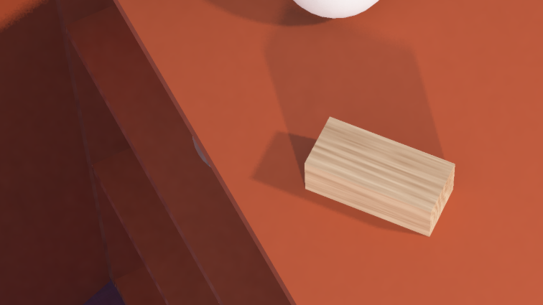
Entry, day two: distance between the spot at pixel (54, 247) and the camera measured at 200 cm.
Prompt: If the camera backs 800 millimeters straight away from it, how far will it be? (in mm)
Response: 2800

